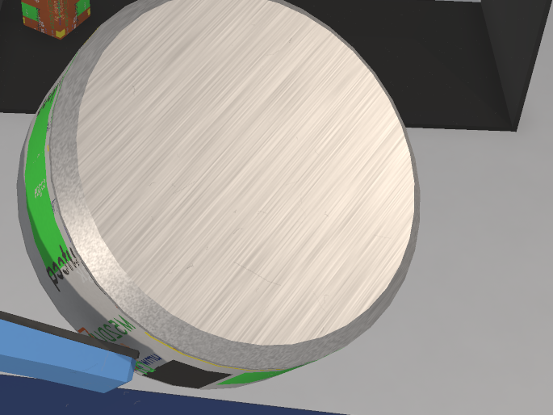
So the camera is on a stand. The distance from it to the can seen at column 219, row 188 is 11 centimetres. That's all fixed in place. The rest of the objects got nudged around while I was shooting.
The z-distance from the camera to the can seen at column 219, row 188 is 11 centimetres.
